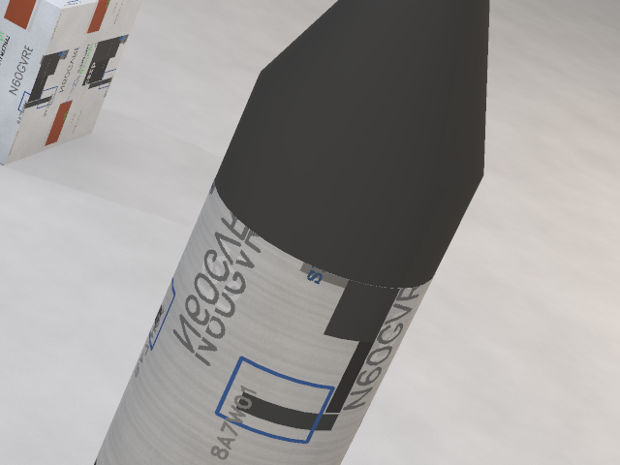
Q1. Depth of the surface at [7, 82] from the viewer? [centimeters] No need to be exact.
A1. The range from the camera to the surface at [7, 82] is 79 cm.

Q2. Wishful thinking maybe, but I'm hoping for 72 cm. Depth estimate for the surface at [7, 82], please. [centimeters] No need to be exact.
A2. The surface at [7, 82] is at a depth of 79 cm.

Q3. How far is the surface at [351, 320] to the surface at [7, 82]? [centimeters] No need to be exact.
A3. As the crow flies, the surface at [351, 320] to the surface at [7, 82] is 38 cm.

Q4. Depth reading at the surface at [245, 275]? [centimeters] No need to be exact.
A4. Seen from the camera, the surface at [245, 275] lies at a depth of 46 cm.

